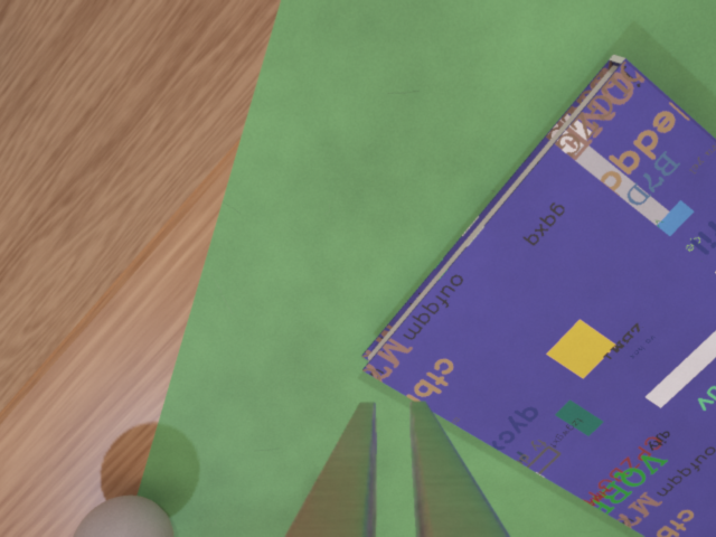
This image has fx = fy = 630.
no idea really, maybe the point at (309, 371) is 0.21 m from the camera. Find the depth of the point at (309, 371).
0.253 m.
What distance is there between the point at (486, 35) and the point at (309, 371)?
Estimated: 0.14 m.
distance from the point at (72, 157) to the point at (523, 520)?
It's about 0.74 m.
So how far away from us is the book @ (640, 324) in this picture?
0.236 m or so.
